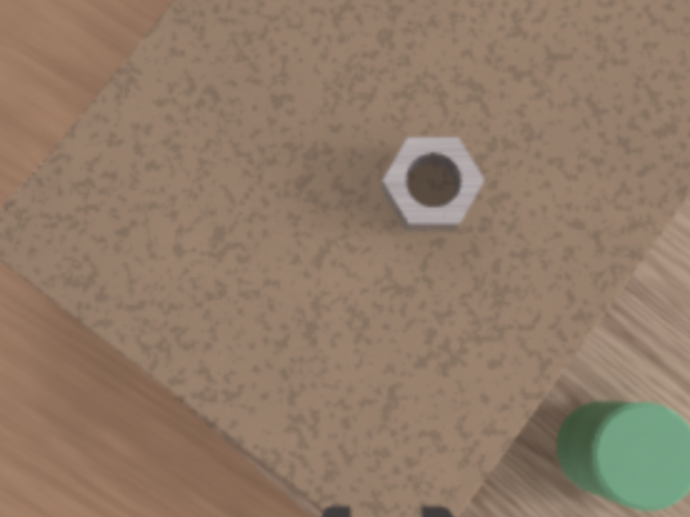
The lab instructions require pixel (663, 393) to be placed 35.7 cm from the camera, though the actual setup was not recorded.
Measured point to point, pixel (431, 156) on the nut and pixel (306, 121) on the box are 4.1 cm apart.
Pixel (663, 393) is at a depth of 36.9 cm.
